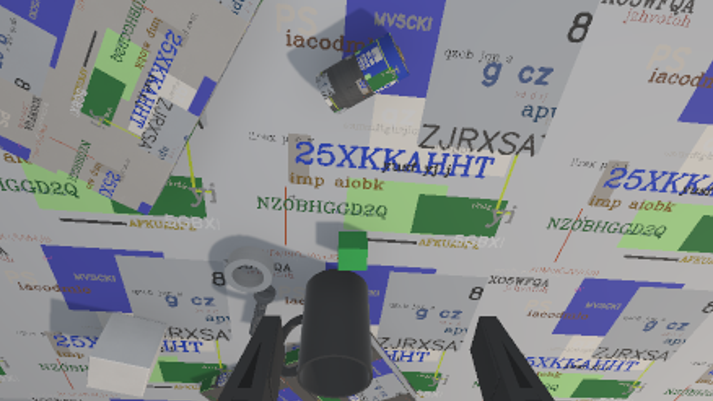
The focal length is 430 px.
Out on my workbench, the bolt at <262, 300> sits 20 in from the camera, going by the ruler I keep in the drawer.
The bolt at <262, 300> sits 20 in from the camera.
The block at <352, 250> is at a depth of 18.1 in.
